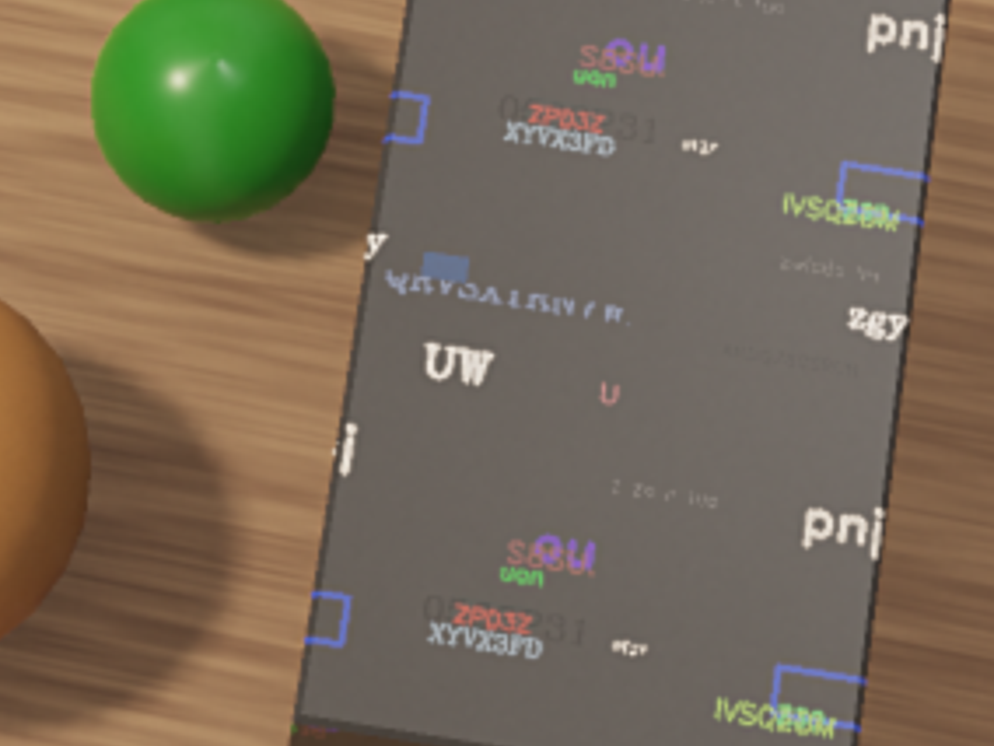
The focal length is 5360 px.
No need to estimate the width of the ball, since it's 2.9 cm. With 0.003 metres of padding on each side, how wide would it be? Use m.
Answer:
0.035 metres
